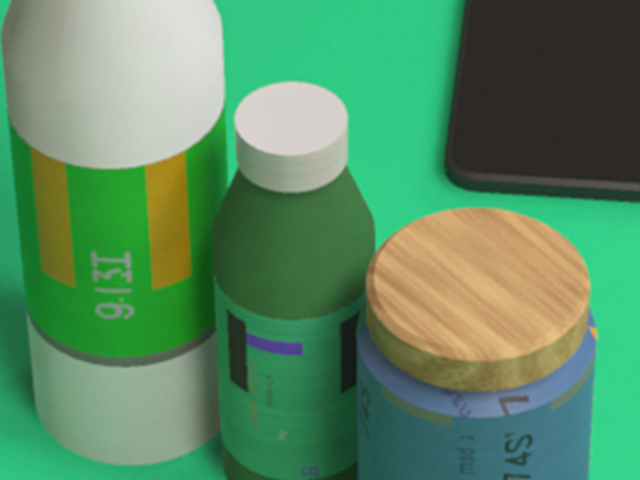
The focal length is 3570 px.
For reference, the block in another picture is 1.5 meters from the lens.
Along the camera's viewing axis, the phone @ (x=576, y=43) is 1.166 meters out.
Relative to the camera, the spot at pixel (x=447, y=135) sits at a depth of 1.135 meters.
